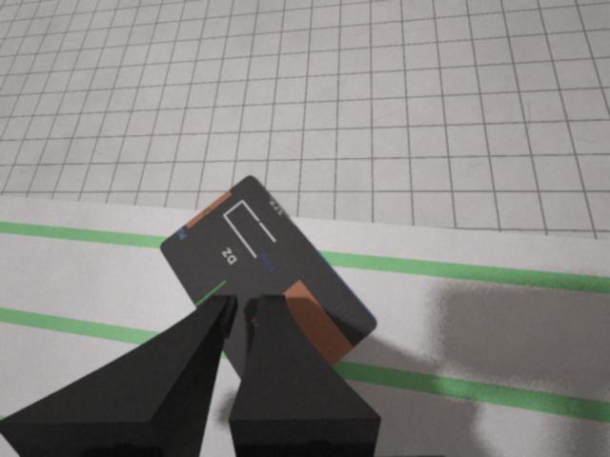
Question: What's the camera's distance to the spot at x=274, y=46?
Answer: Looks like 5.9 in.

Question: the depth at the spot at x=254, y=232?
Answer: Depth: 4.6 in.

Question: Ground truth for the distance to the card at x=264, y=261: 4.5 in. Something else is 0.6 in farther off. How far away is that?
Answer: Going by the figure you gave, it's 5.1 in.

